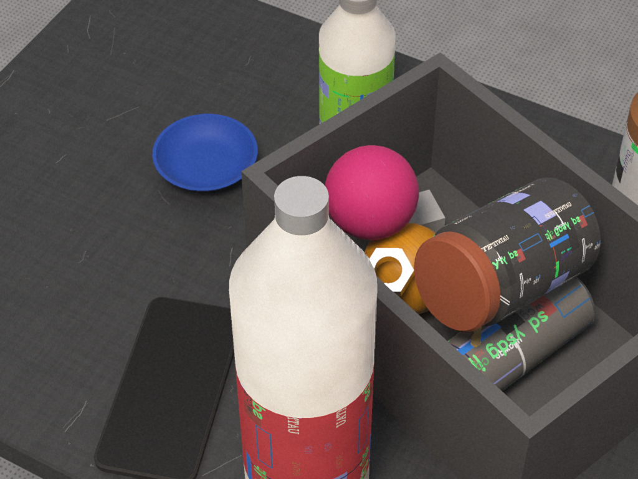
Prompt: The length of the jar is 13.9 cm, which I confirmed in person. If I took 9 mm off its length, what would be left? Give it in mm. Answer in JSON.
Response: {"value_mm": 130}

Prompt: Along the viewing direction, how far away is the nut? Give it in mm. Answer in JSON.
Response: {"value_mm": 1050}

